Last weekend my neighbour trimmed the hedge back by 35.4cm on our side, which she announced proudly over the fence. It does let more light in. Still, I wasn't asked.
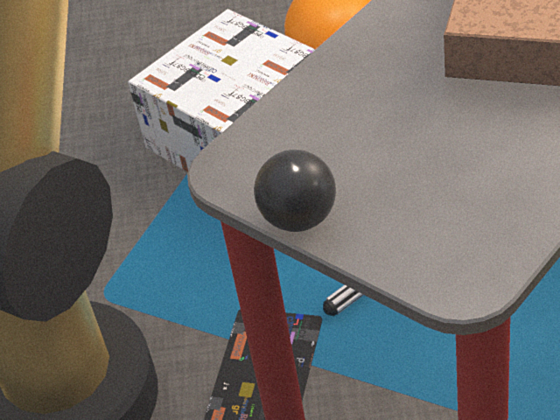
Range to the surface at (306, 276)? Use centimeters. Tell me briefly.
Its depth is about 75.6cm.
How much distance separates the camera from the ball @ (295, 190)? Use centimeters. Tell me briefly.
Close to 43cm.
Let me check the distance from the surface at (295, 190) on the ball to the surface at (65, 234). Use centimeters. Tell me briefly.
Roughly 18.6cm.
